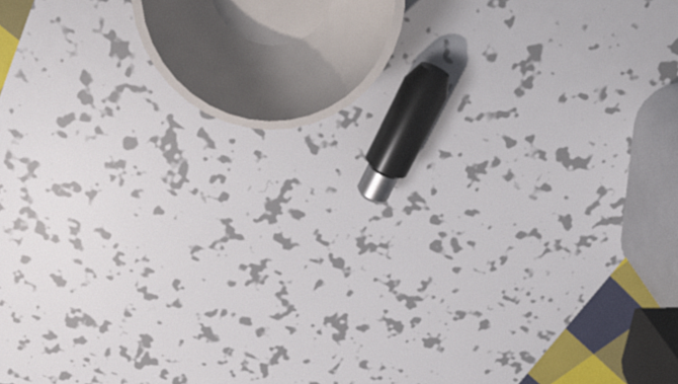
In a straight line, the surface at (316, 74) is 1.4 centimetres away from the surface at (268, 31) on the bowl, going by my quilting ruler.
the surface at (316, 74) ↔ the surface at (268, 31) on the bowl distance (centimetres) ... 1.4
